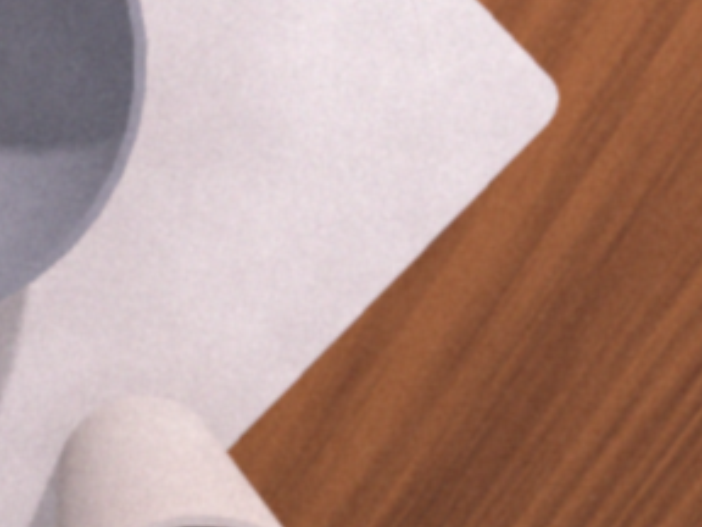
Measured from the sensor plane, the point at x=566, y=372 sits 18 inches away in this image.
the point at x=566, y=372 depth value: 18 inches
